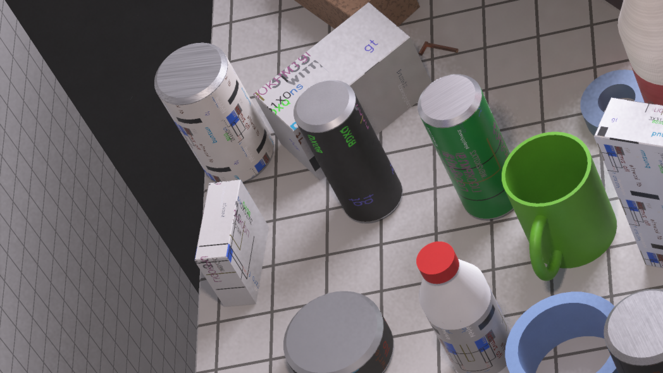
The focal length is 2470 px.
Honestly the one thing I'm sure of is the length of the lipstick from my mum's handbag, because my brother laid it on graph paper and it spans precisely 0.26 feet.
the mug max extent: 0.4 feet.
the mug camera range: 6.4 feet.
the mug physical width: 0.2 feet.
